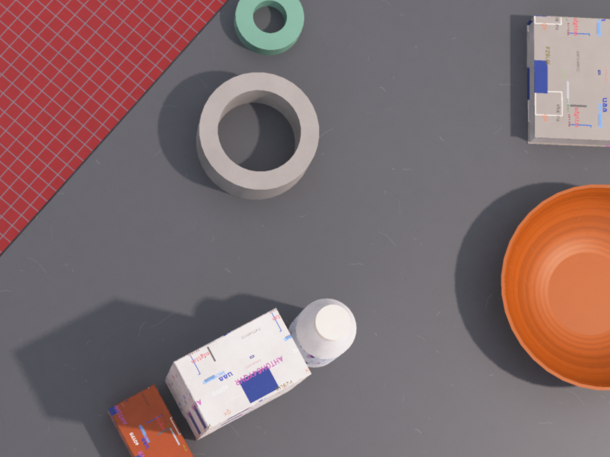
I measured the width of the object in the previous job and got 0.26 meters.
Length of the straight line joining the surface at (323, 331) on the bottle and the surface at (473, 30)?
0.37 meters
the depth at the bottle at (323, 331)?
1.54 meters
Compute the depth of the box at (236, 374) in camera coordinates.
1.48 meters
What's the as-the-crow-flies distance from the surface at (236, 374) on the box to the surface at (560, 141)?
0.43 meters
